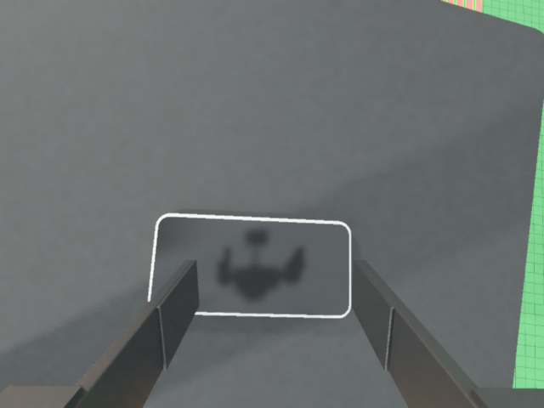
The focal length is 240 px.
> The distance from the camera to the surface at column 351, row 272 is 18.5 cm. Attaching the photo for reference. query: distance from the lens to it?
18.5 cm.
